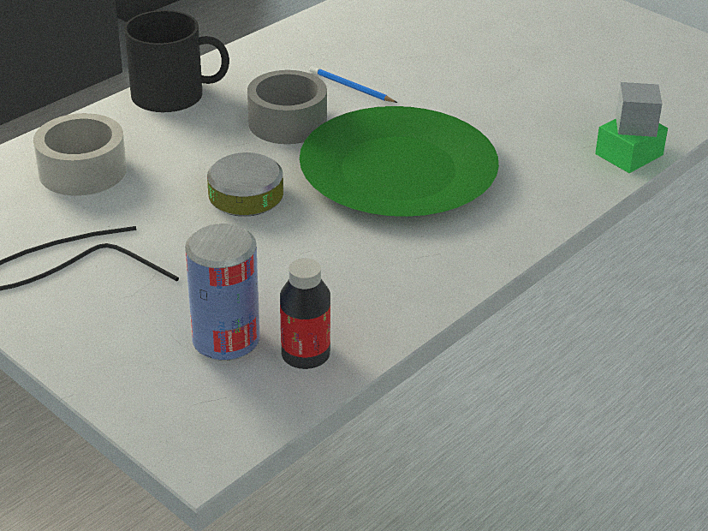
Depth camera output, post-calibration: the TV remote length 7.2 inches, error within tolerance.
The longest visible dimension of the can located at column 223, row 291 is 5.2 inches.
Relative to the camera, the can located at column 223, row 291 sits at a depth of 47 inches.
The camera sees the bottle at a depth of 47.5 inches.
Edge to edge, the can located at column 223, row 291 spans 2.5 inches.
